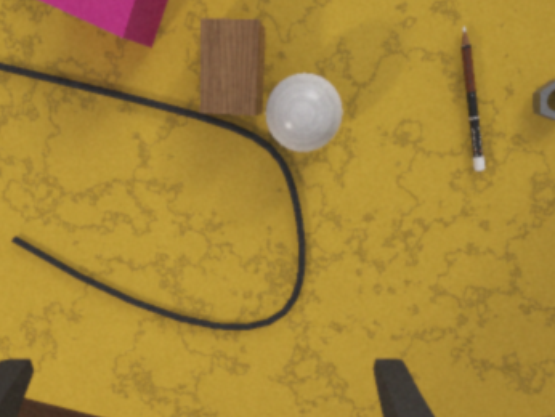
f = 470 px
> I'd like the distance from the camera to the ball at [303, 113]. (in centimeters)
33cm.
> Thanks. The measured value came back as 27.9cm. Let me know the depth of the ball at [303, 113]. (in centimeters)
27.9cm.
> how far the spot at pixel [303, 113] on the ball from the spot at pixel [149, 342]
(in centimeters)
22.2cm.
